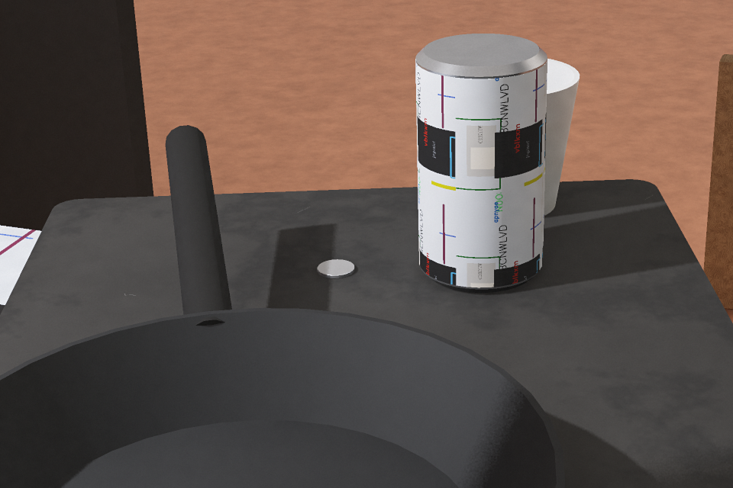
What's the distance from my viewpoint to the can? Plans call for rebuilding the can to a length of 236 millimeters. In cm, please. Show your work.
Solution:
Physical size ~ 13.3 cm
Endpoints: (481, 33), (481, 292)
Apparent size = 292 - 33 = 259 px
Focal length ~ 1380 px
Distance = focal length * physical size / apparent size = 1380 * 13.3 / 259 = 70.9 cm
